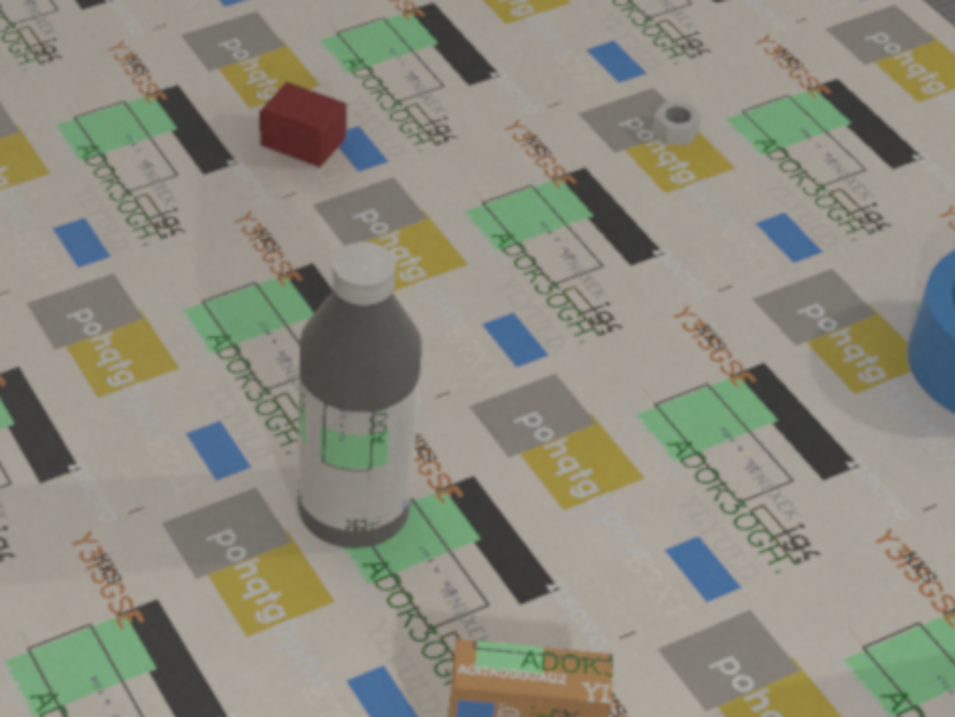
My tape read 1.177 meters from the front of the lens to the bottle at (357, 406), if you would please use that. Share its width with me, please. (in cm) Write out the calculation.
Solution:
Depth ≈ 117.7 cm, as given
Endpoints: (300, 394), (417, 397)
Apparent size = √((417 − 300)² + (397 − 394)²) = 117 px
Focal length ≈ 2150 px
Real size = depth × apparent size / focal length = 117.7 × 117 / 2150 = 6.4 cm
